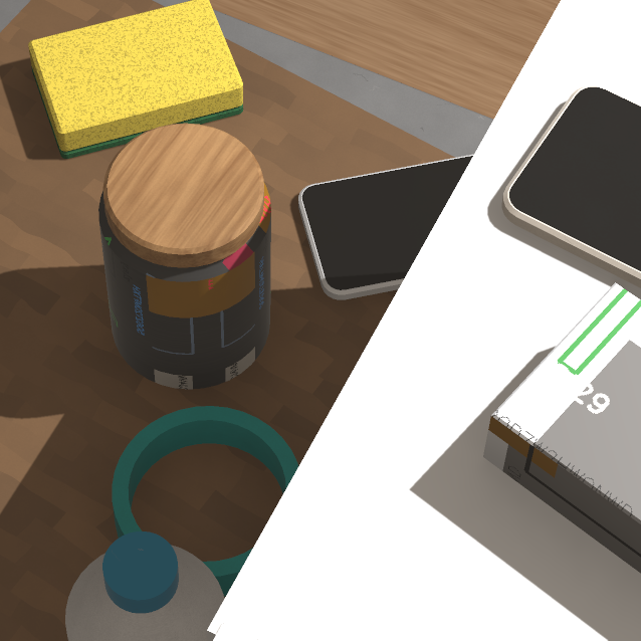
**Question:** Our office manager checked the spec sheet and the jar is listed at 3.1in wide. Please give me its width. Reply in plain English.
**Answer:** According to the information above, 3.1in.

